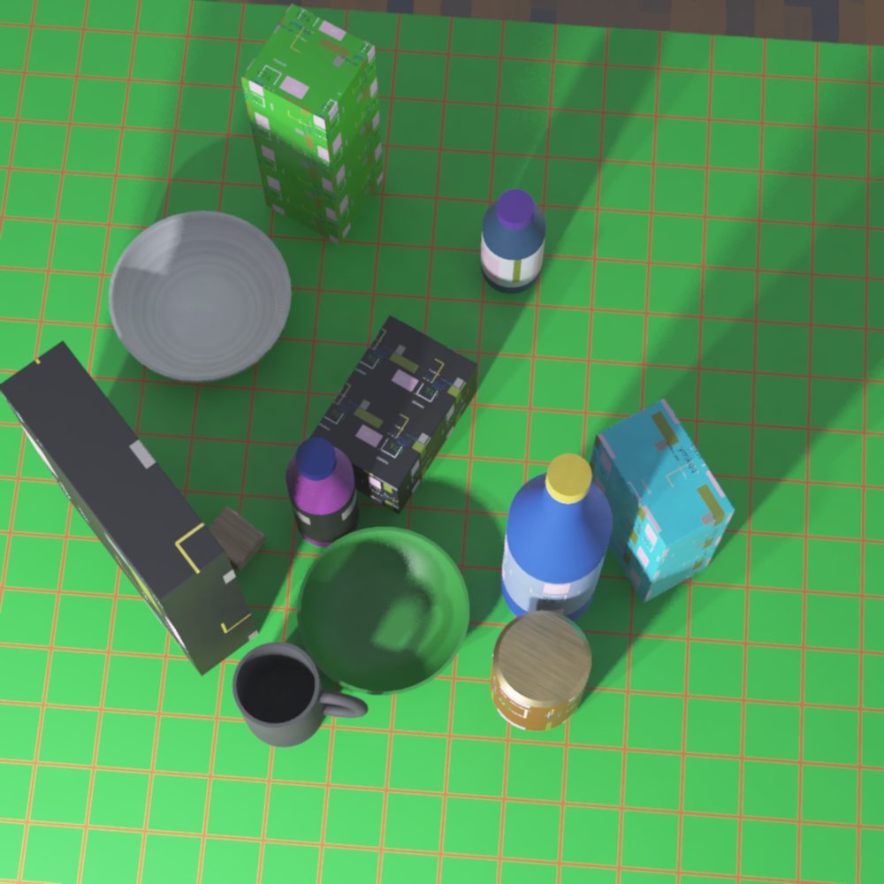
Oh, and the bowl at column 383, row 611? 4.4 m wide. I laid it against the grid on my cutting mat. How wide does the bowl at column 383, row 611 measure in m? That 4.4 m doesn't fit this picture. I'd estimate 0.14 m.
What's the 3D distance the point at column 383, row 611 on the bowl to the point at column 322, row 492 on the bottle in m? I get 0.15 m.
